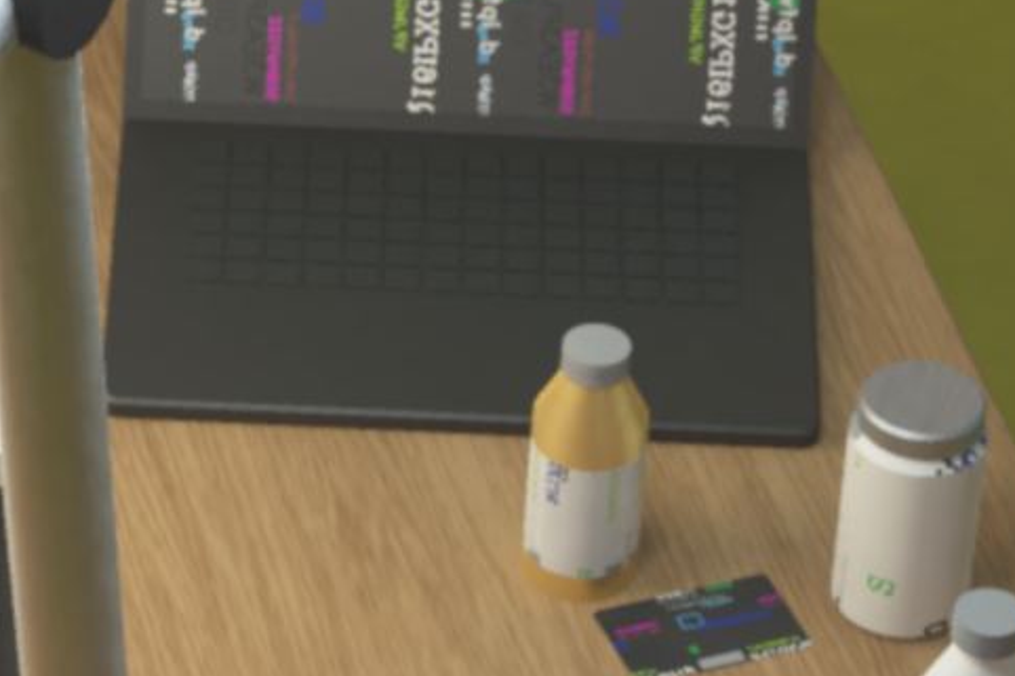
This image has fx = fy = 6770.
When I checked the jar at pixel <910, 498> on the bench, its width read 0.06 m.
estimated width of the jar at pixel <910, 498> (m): 0.06
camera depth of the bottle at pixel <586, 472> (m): 3.04
